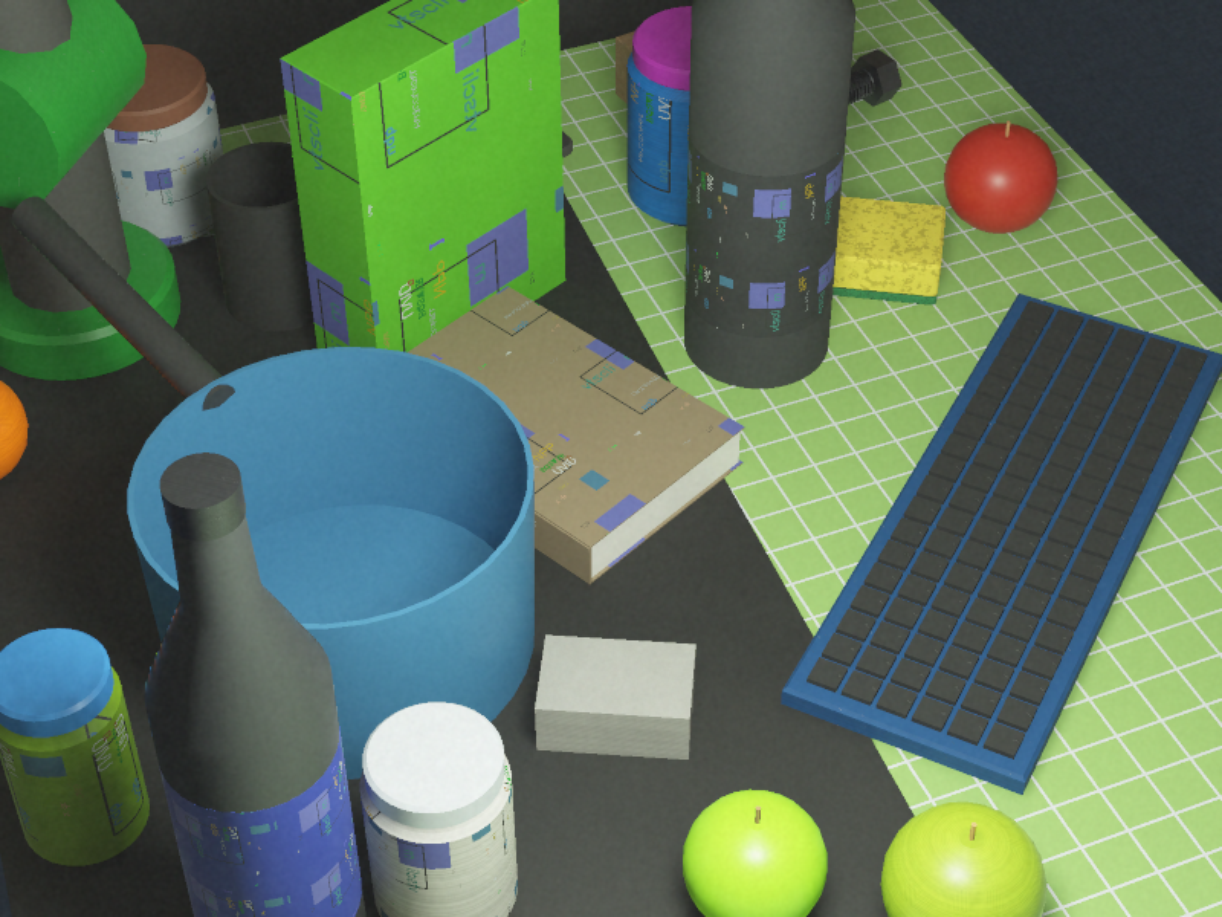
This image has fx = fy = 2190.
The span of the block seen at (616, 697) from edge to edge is 77mm.
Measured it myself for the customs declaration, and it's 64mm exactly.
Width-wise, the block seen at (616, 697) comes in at 64mm.
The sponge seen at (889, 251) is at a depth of 1113mm.
